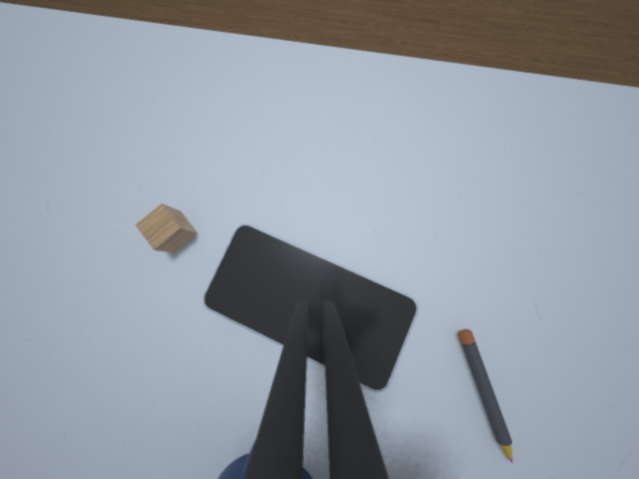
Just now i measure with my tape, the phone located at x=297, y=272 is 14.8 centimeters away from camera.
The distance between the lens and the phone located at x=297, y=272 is 14.8 centimeters.
